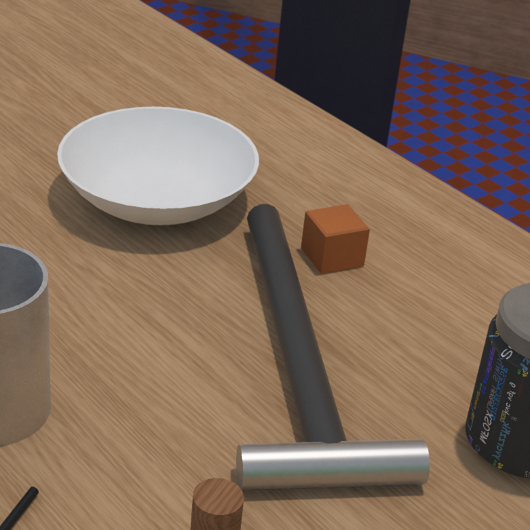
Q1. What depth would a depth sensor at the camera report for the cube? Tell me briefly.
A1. The depth is 90.9 centimetres.

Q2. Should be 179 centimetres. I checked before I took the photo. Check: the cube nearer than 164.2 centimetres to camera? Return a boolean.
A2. false

